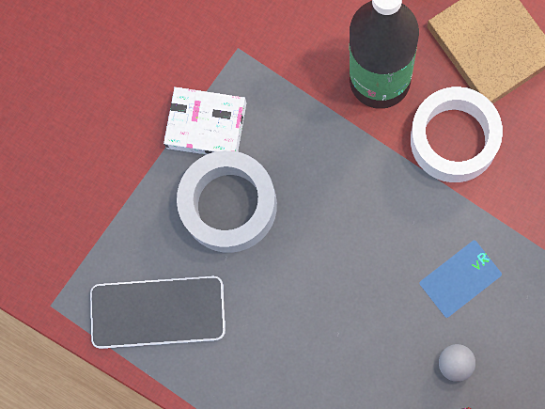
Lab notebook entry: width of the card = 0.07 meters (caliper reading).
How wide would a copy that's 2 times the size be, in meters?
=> 0.14 meters
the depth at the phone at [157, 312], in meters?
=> 1.92 meters
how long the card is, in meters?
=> 0.11 meters
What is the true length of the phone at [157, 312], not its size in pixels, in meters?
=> 0.2 meters
